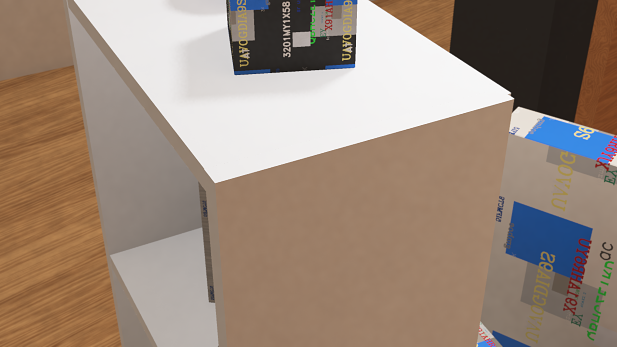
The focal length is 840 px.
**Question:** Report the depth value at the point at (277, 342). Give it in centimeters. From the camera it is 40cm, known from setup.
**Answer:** The stated value is 40cm.

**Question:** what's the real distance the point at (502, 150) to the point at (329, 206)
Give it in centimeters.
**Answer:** I get 9.6cm.

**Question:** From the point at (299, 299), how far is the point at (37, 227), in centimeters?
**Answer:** Straight line: 184.9cm.

